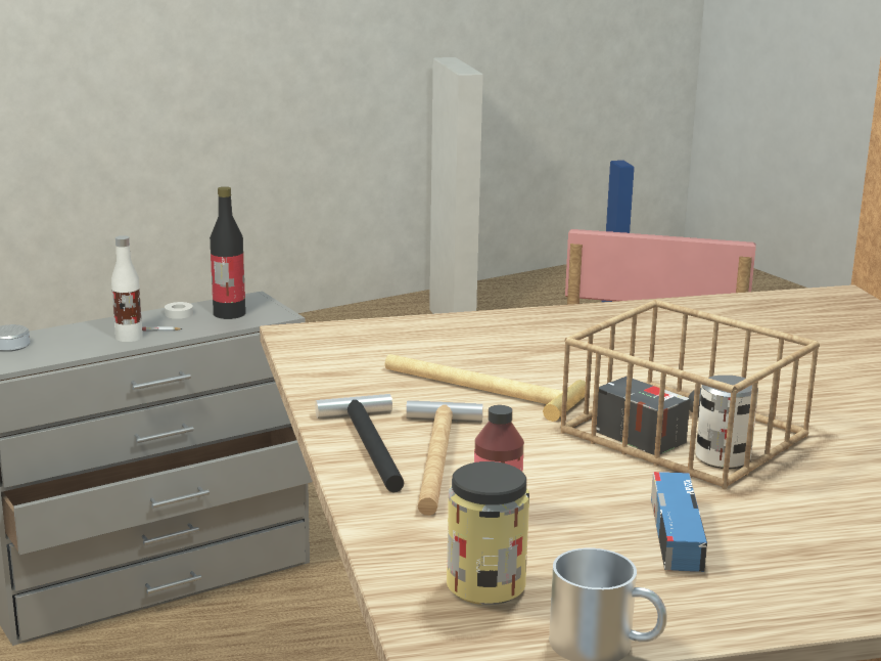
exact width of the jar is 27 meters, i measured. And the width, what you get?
27 meters can't be right. It looks like about 0.09 meters.

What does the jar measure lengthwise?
About 0.16 meters

